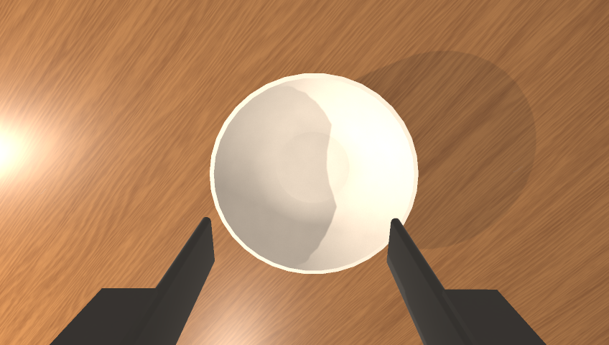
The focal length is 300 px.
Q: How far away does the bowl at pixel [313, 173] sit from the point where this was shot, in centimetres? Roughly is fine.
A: It's about 26 cm away.
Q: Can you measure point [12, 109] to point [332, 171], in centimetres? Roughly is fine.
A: Just about 27 cm.
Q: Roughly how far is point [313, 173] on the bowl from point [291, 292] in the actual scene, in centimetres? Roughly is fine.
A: Just about 12 cm.
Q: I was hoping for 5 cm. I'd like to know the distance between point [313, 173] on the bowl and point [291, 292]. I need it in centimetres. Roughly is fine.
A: roughly 12 cm
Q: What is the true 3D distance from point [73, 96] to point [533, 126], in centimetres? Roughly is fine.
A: I get 38 cm.
